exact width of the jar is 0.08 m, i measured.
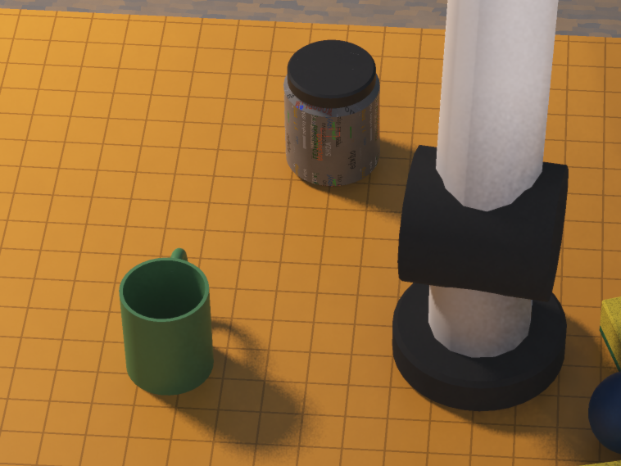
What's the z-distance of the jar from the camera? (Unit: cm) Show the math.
Physical size = 8.0 cm (as stated)
Edges: (284, 113), (379, 113)
Apparent size = 379 - 284 = 95 px
Focal length ≈ 2660 px
Distance from the camera = focal length × physical size / apparent size = 2660 × 8.0 / 95 = 224.0 cm
